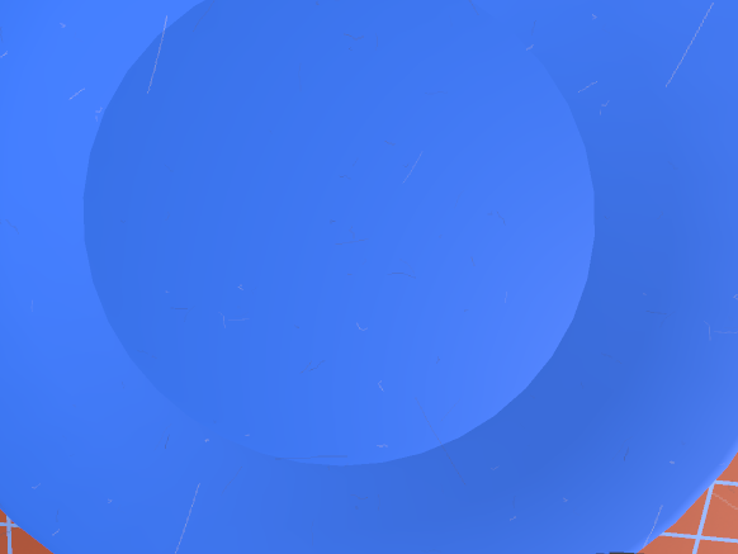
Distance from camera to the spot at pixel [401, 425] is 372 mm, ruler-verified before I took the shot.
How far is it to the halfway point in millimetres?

186 mm.

